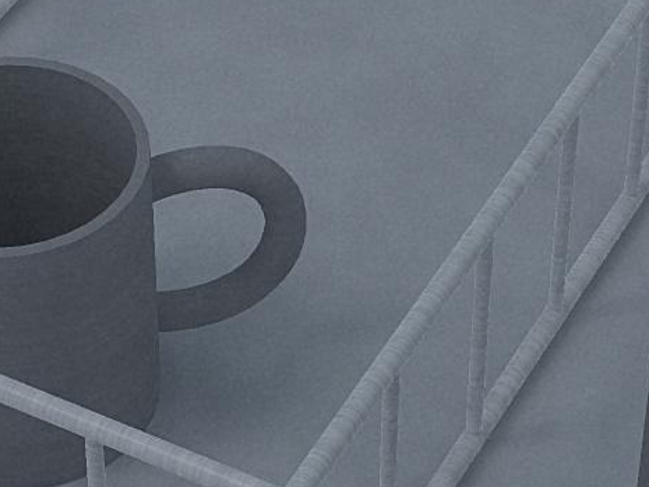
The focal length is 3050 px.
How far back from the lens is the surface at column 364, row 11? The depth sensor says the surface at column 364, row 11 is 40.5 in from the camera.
Using the given value, 40.5 in.
